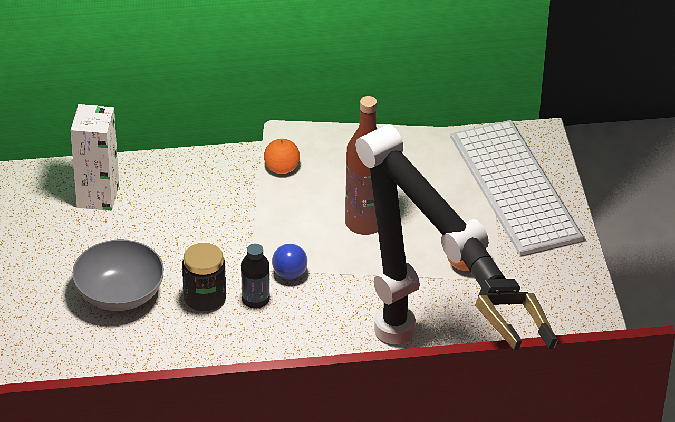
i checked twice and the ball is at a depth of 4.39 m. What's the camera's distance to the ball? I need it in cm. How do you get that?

Distance = 439.0 cm (as stated)
So the depth is 439.0 cm.
